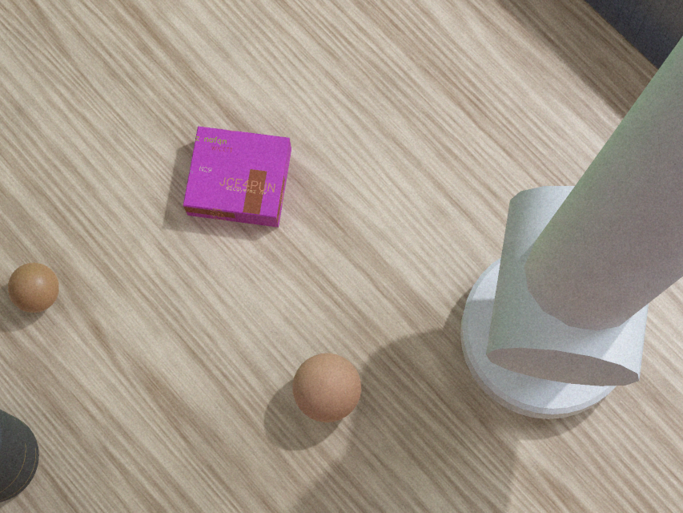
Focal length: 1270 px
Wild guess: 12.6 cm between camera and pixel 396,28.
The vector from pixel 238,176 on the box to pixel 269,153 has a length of 3.4 cm.
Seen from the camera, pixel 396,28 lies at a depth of 116 cm.
